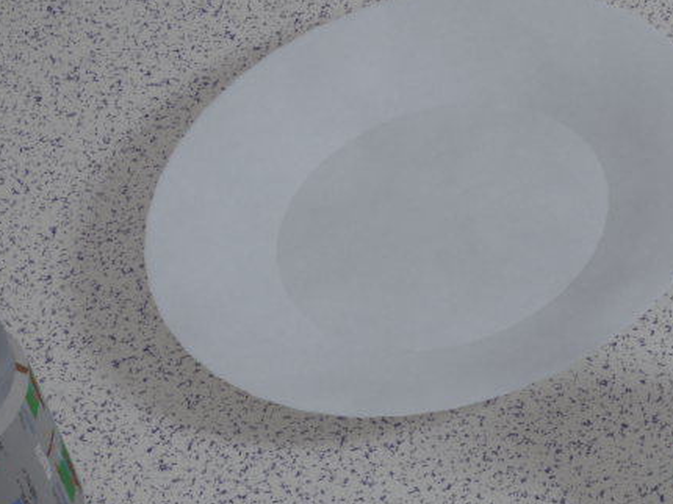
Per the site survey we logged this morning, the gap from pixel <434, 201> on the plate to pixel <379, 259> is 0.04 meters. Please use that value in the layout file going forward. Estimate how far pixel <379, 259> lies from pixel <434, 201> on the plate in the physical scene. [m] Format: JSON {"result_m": 0.04}
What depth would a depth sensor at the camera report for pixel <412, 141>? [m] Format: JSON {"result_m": 2}
